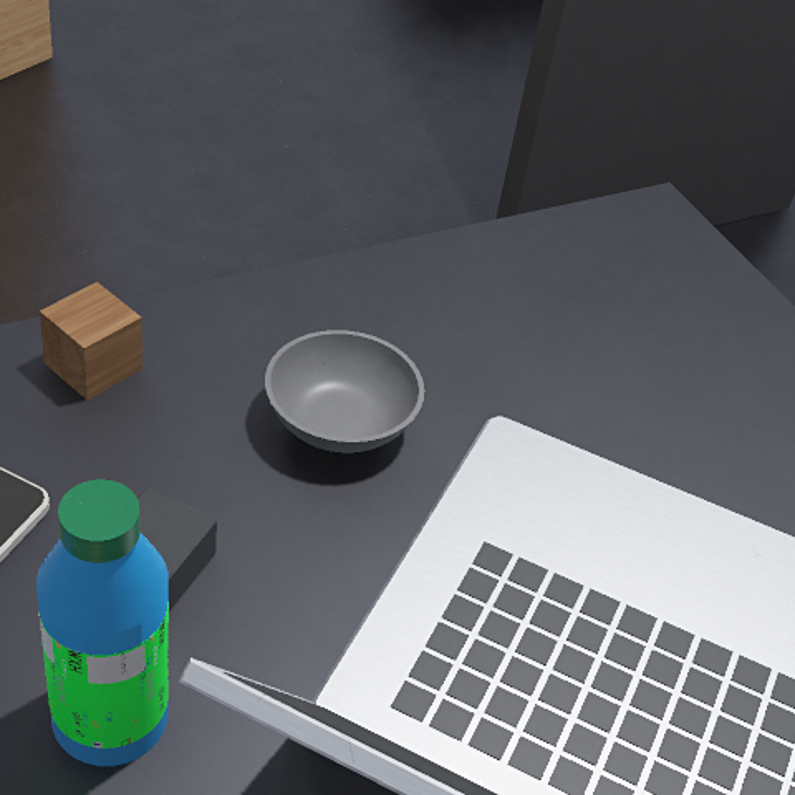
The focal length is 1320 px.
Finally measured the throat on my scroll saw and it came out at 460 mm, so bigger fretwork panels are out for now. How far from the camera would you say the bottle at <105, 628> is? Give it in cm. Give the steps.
Real size ~ 5.0 cm
Edge pixels: (40, 623), (168, 623)
Size in pixels = 168 - 40 = 128 px
Distance from the camera = focal length * real size / size in pixels = 1320 * 5.0 / 128 = 51.6 cm
